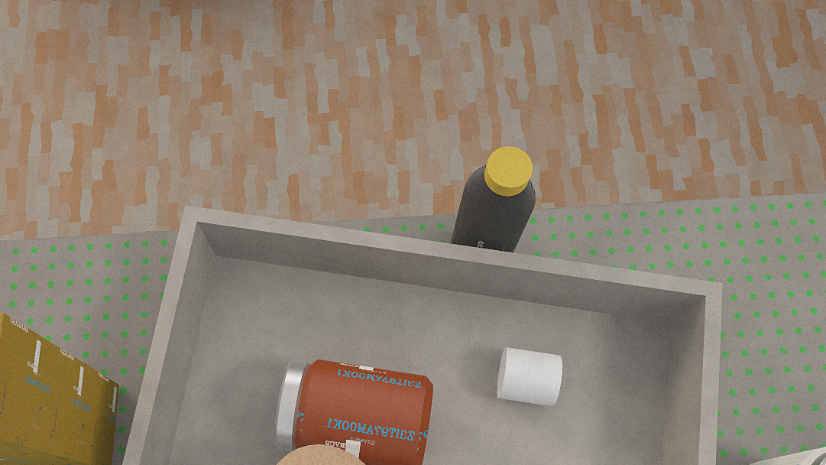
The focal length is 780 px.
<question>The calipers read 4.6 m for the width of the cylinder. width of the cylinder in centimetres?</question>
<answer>4.6 m can't be right. It looks like about 4.6 cm.</answer>
